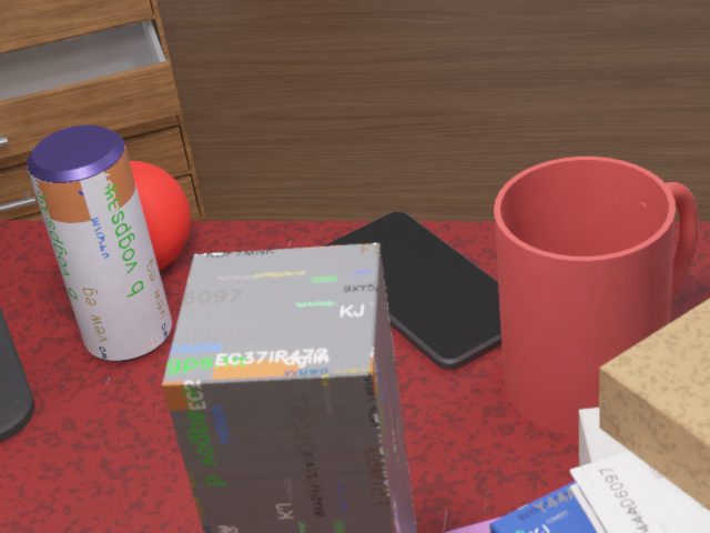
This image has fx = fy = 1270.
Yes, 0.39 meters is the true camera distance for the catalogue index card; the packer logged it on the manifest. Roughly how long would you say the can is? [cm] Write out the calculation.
Distance from the camera ≈ 71.4 cm
Edge pixels: (67, 127), (139, 357)
Span in pixels = √((139 − 67)² + (357 − 127)²) = 241 px
Physical span = distance from the camera × span in pixels ÷ focal length = 71.4 × 241 ÷ 1270 = 13.5 cm
